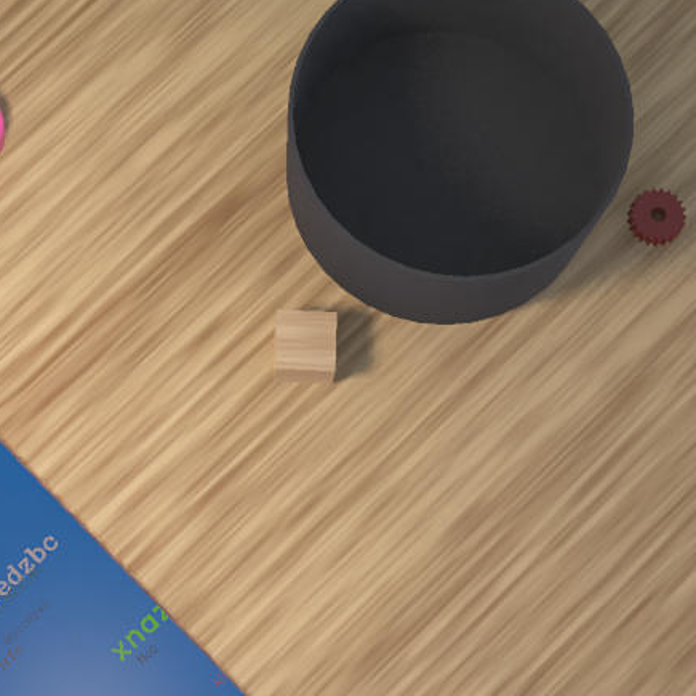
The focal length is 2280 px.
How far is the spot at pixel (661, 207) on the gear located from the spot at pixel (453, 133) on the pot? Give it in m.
0.14 meters

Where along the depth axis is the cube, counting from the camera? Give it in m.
1.37 meters

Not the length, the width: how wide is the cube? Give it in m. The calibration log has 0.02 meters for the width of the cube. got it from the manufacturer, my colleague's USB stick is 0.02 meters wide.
0.02 meters

